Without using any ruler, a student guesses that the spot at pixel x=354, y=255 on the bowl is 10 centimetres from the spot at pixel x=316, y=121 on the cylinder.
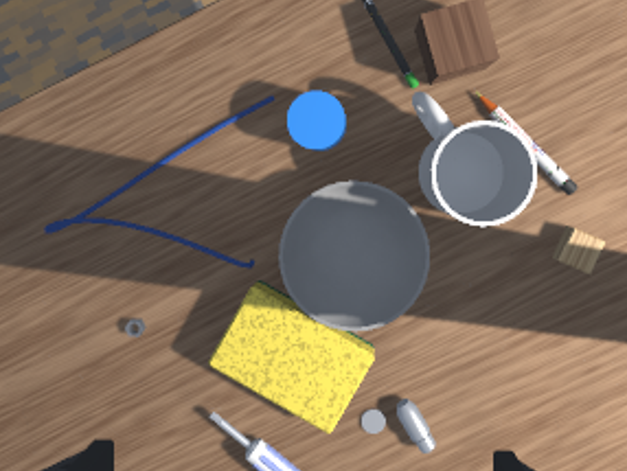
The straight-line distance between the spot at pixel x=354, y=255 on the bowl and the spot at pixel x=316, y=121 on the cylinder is 11 centimetres.
